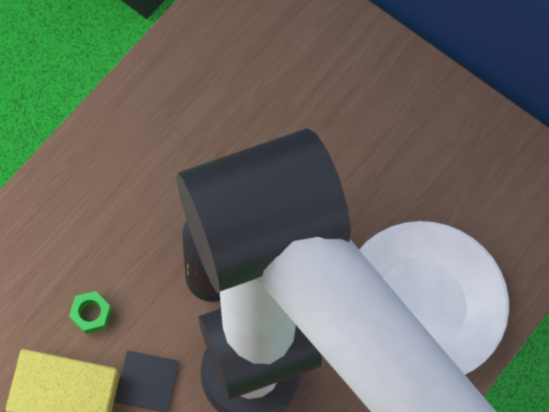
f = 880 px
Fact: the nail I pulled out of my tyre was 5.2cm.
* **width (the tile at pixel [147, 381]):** 5.6cm.
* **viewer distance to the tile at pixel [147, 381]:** 94cm.
